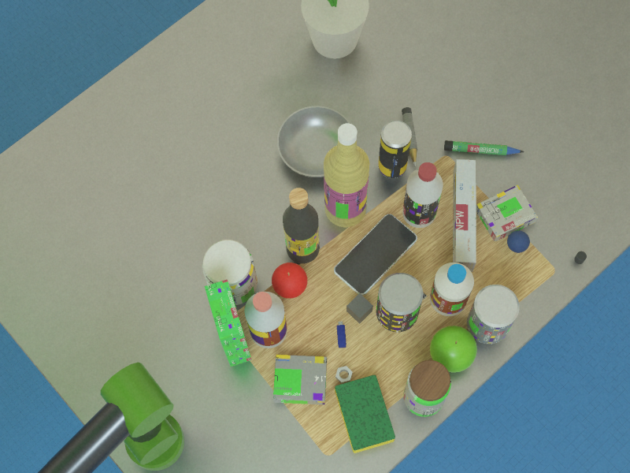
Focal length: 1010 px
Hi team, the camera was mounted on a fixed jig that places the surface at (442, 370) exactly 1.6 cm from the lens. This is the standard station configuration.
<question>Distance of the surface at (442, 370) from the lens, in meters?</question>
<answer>It looks closer to 1.59 m, so I'd double-check that 1.6 cm.</answer>
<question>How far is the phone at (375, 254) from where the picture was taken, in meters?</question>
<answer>~1.79 m.</answer>
